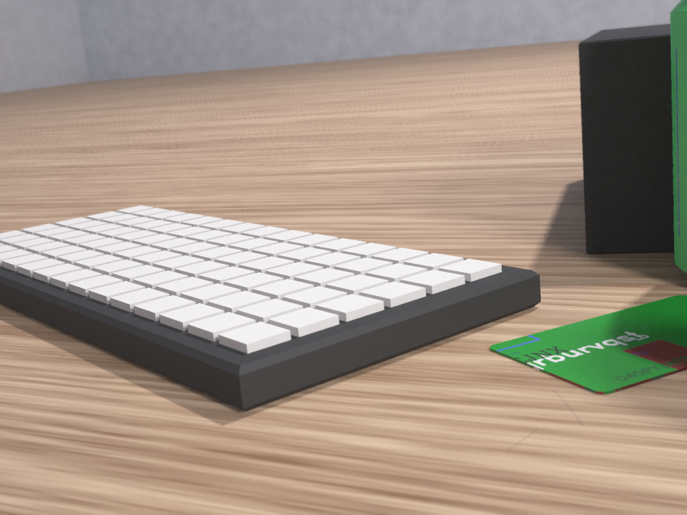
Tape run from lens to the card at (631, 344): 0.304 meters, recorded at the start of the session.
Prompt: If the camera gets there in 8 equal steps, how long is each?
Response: 0.038 meters

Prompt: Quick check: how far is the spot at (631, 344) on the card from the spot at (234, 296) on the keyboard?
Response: 0.135 meters

